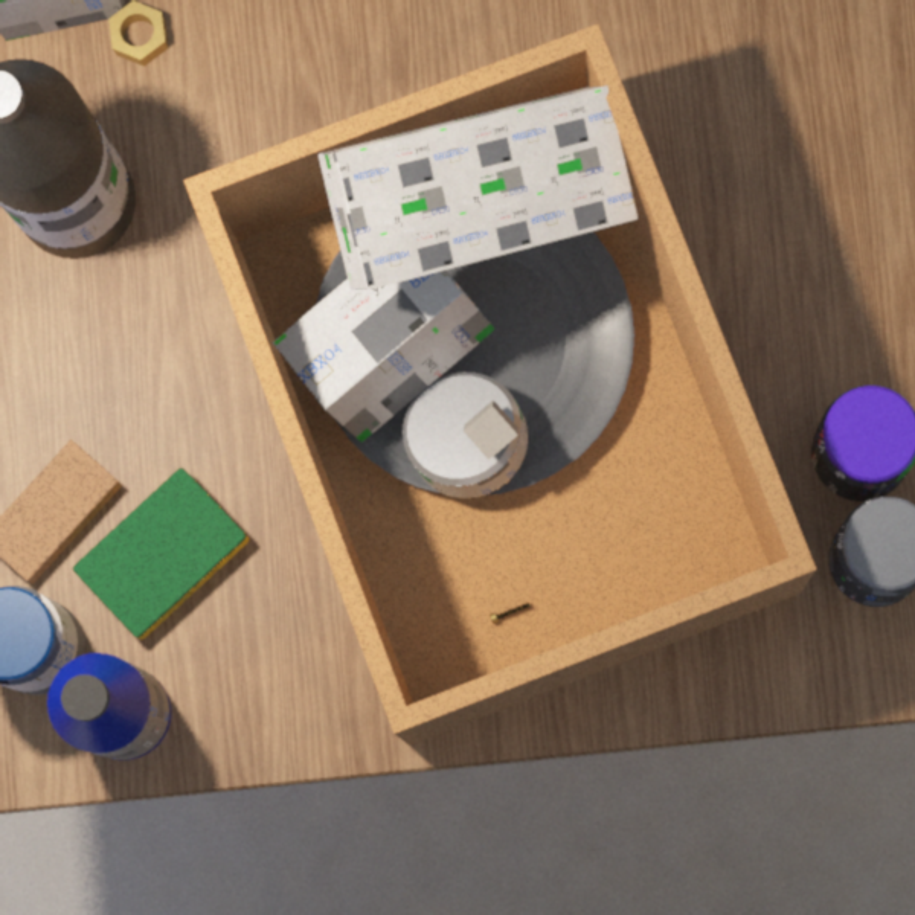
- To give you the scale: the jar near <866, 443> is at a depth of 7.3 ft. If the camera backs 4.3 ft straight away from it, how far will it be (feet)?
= 11.6
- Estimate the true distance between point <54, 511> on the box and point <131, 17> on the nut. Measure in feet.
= 1.2
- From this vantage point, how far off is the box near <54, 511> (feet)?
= 7.5
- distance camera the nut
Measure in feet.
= 7.7
